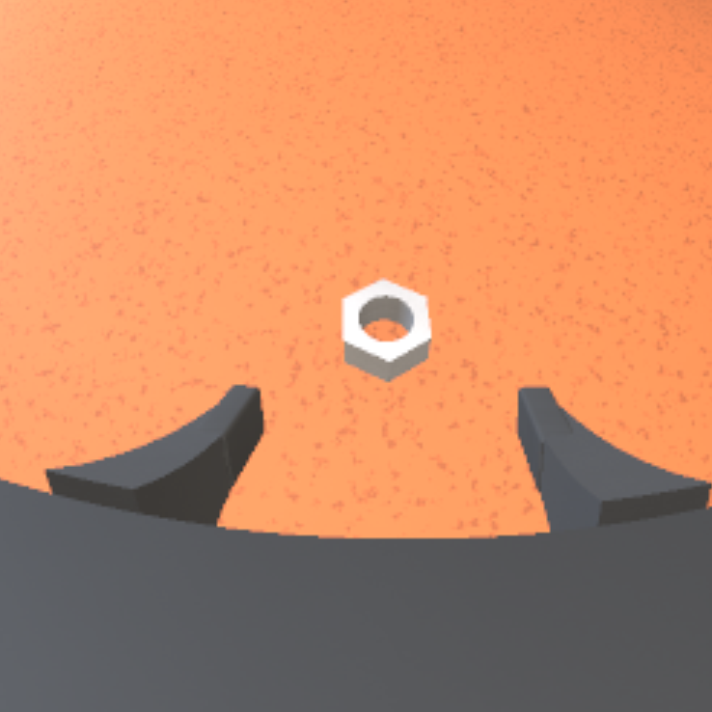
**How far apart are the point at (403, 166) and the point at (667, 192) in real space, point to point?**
about 15.4 centimeters

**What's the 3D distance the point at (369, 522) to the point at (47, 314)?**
about 16.4 centimeters

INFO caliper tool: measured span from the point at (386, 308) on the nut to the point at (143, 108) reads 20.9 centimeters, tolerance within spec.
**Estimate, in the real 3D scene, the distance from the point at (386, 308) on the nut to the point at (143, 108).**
20.9 centimeters

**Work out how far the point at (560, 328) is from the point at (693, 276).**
about 8.3 centimeters

